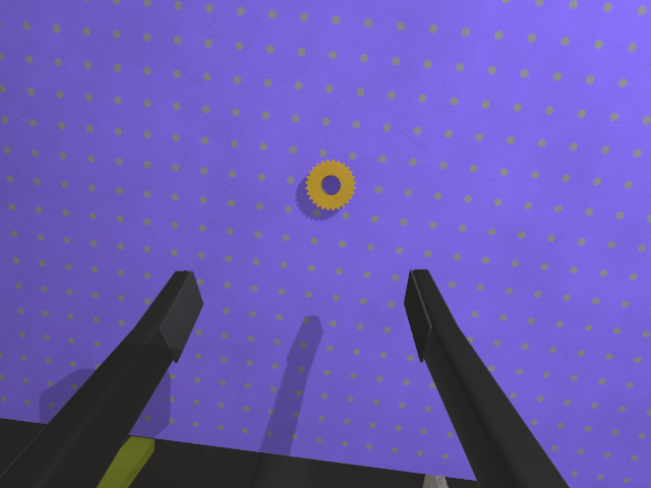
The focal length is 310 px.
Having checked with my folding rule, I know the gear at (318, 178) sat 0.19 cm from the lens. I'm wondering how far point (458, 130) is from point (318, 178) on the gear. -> My estimate is 0.09 m.
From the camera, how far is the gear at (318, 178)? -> I think there's been a mix-up: it looks like 0.19 m, not 0.19 cm.
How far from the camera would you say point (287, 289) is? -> 0.22 m or so.
